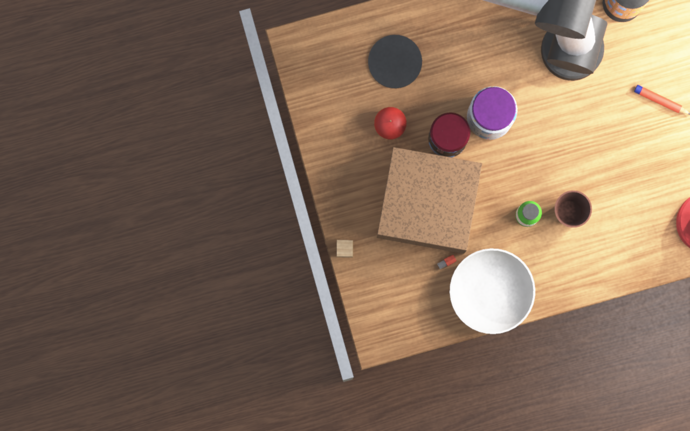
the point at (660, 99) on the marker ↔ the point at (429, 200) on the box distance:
0.49 m
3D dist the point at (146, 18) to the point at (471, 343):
1 m
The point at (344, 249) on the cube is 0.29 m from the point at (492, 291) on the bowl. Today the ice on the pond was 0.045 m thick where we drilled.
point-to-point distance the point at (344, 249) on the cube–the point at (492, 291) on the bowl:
0.29 m
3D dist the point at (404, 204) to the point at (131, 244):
0.92 m
